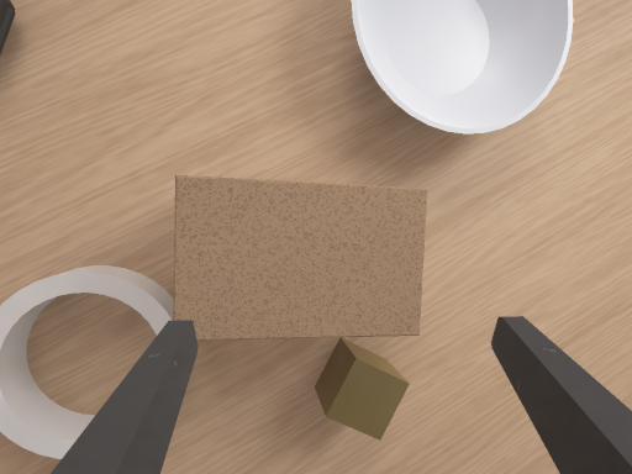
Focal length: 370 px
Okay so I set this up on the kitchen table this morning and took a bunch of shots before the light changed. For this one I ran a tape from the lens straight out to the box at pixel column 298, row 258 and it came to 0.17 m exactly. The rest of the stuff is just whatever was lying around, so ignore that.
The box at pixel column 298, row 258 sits 0.17 m from the camera.
